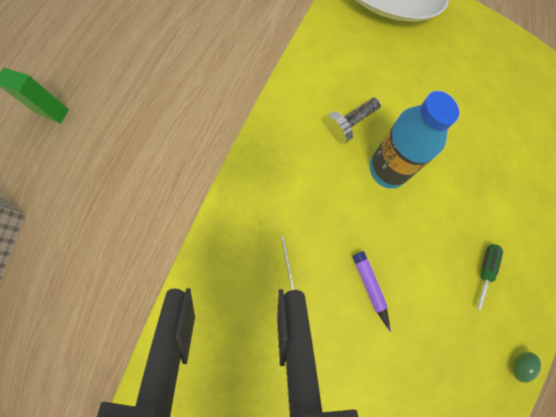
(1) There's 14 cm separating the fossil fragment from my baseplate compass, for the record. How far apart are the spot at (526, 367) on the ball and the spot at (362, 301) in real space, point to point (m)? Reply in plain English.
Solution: Straight-line distance, the spot at (526, 367) on the ball to the spot at (362, 301): 0.234 m.
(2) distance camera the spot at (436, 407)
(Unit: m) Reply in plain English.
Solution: The spot at (436, 407) sits 0.316 m from the camera.
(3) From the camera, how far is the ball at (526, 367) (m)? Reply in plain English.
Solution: The camera depth at the ball at (526, 367) is 0.29 m.
